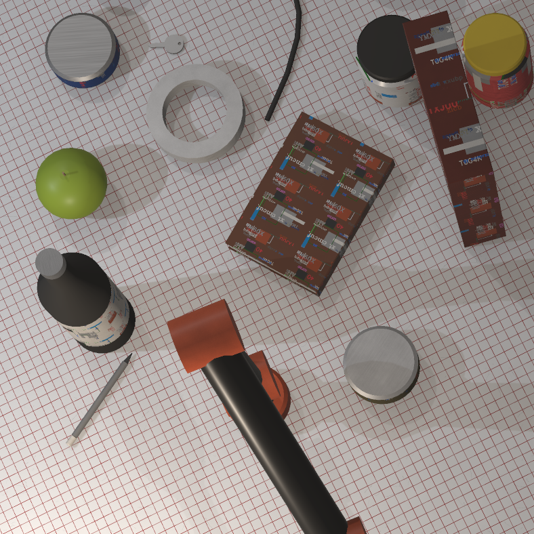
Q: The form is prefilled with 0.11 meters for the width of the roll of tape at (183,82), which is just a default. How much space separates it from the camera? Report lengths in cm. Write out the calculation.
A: Physical size ≈ 11.3 cm
Edges: (153, 135), (239, 92)
Size in pixels = sqrt((239 - 153)^2 + (135 - 92)^2) = 96 px
Focal length ≈ 2730 px
Distance from the camera = focal length * physical size / size in pixels = 2730 * 11.3 / 96 = 321.3 cm
